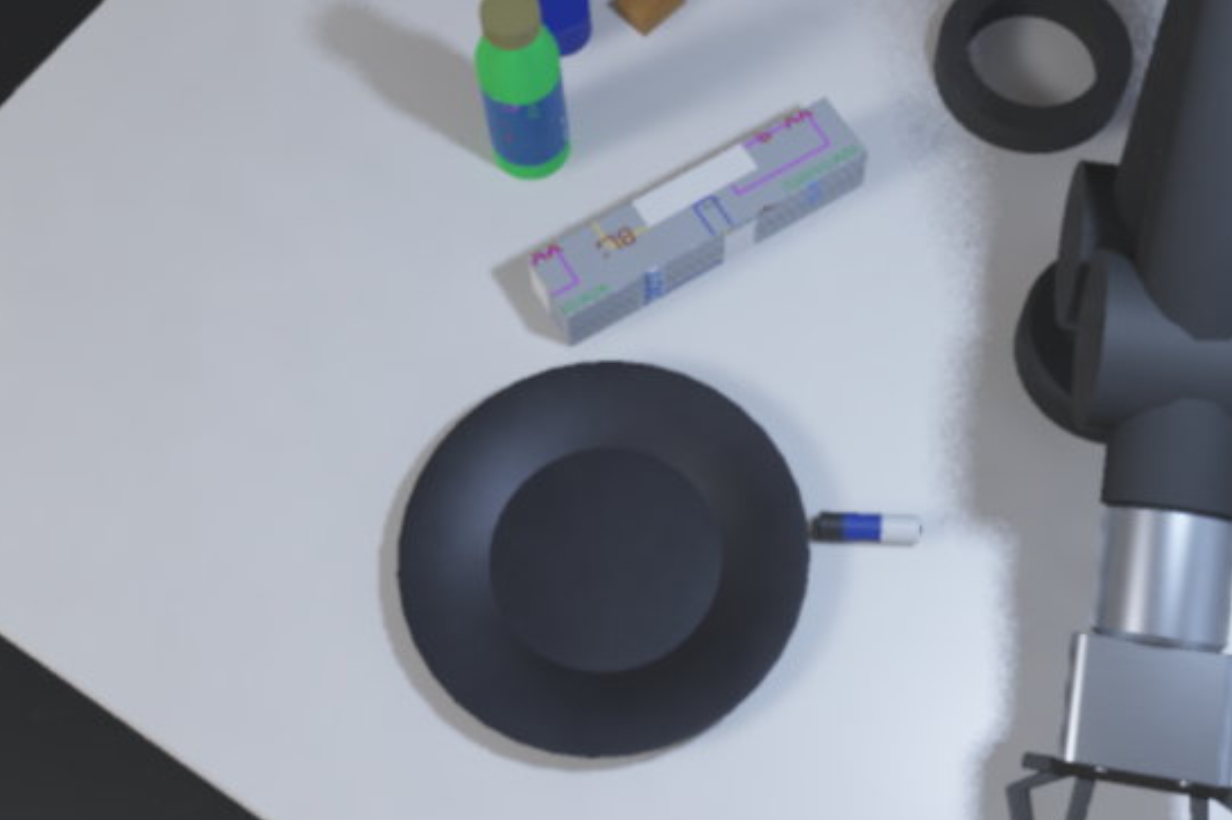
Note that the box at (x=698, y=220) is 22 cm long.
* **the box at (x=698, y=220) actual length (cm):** 22
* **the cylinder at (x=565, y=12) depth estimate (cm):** 119
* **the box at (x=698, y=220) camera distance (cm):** 111
